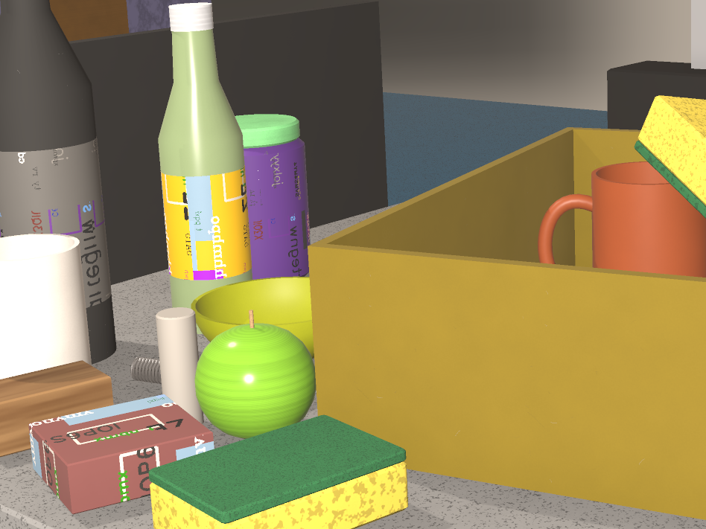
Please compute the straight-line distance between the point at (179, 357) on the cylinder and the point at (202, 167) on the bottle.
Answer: About 0.204 m, straight-line.
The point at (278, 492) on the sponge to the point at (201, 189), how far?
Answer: approx 0.372 m
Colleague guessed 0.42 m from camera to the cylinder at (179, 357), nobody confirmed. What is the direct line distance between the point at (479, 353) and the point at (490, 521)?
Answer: That's roughly 0.086 m.
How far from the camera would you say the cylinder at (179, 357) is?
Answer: Estimated at 0.849 m.
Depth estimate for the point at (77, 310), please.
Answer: Estimated at 0.903 m.
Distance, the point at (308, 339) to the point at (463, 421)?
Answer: They're about 0.197 m apart.
